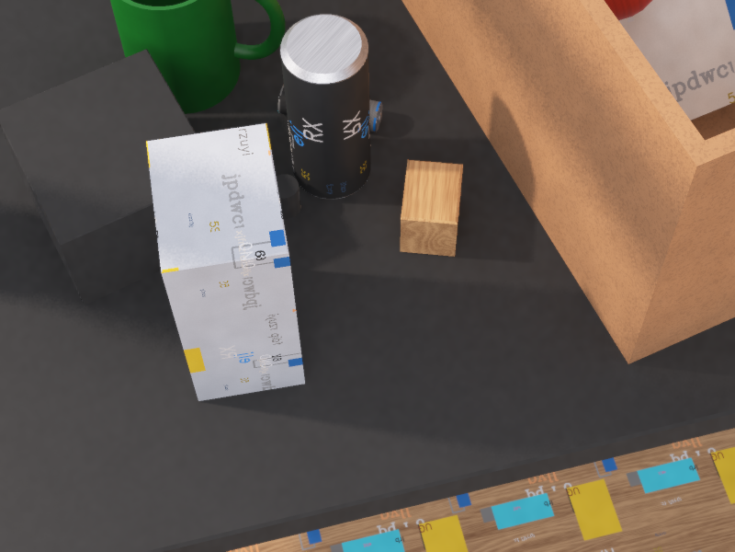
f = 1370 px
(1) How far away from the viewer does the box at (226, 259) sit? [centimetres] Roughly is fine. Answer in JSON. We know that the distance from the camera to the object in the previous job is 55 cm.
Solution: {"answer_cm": 71}
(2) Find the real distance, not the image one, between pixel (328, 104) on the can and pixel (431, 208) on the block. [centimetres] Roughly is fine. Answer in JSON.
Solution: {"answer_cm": 10}
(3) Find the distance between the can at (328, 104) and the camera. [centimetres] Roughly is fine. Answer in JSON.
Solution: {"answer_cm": 83}
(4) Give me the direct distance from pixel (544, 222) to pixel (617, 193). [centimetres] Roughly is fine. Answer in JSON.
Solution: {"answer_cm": 13}
